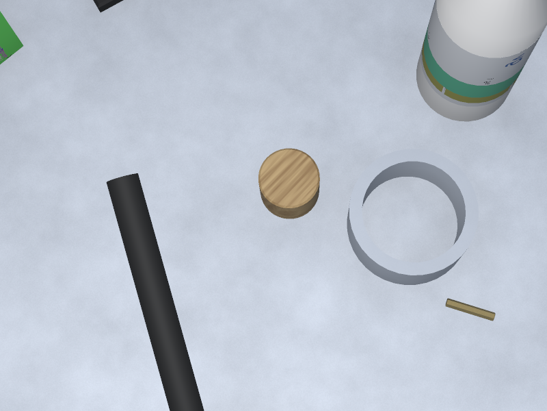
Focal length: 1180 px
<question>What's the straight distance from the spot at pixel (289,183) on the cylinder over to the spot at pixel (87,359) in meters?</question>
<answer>roughly 0.205 meters</answer>
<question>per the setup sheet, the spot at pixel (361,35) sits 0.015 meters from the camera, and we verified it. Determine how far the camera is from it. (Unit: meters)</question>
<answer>I think there's been a mix-up: it looks like 0.95 meters, not 0.015 meters.</answer>
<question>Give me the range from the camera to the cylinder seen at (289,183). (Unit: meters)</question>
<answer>roughly 0.882 meters</answer>
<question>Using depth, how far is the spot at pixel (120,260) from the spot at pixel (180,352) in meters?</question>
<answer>roughly 0.158 meters</answer>
